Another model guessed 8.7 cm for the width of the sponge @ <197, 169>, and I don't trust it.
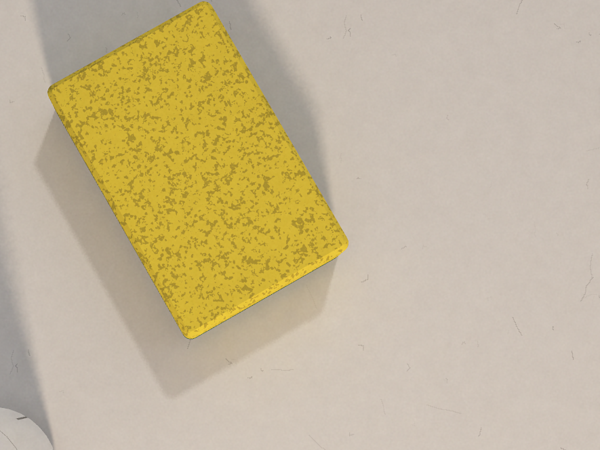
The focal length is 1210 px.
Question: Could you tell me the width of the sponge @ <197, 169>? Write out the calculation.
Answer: Depth ~ 46.2 cm
Endpoints: (115, 216), (279, 122)
Size in pixels = sqrt((279 - 115)**2 + (216 - 122)**2) = 189 px
Physical size = depth * size in pixels / focal length = 46.2 * 189 / 1210 = 7.2 cm
